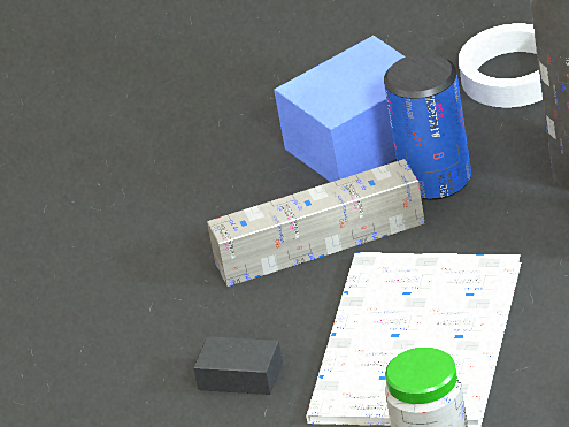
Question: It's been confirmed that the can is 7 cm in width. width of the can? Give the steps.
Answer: Actual size = 7.0 cm (your figure)
There's nothing to calculate: the width is 7.0 cm.
